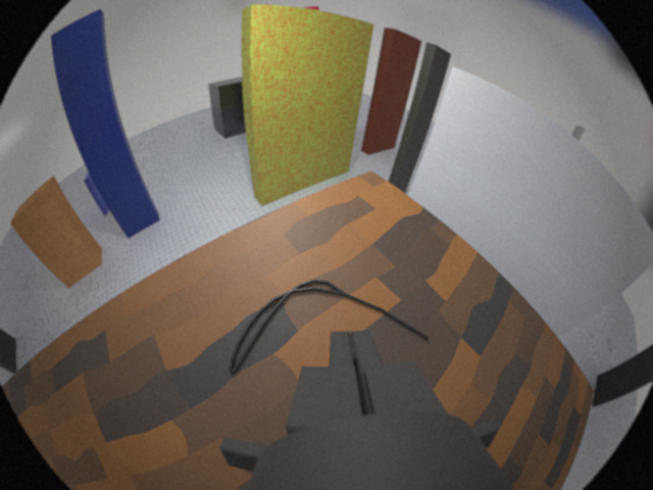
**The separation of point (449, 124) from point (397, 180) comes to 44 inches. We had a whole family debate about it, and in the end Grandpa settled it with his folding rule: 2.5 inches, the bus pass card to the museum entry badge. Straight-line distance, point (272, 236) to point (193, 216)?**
56.7 inches

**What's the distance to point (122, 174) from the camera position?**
35.9 inches

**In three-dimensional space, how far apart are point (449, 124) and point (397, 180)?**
44 inches

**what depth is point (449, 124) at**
16.5 inches

